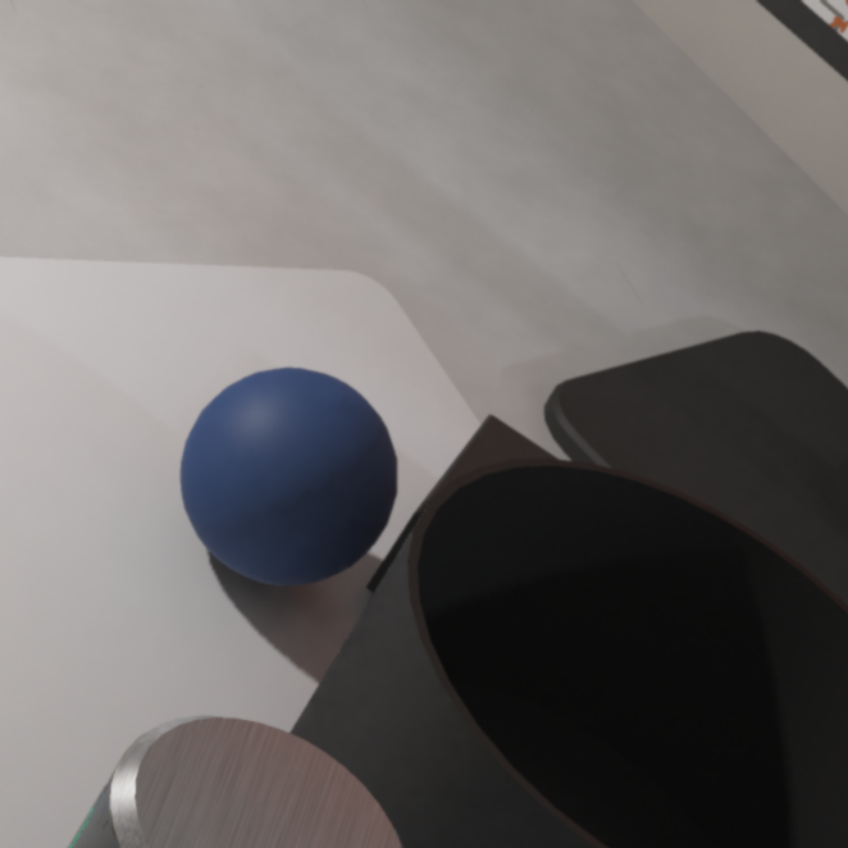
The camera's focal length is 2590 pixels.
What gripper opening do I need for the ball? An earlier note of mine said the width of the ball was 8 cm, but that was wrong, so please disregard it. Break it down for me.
Distance from the camera ≈ 78.7 cm
Edges: (193, 524), (386, 427)
Apparent span = √((386 - 193)² + (524 - 427)²) = 216 px
Actual span = distance from the camera × apparent span / focal length = 78.7 × 216 / 2590 = 6.6 cm
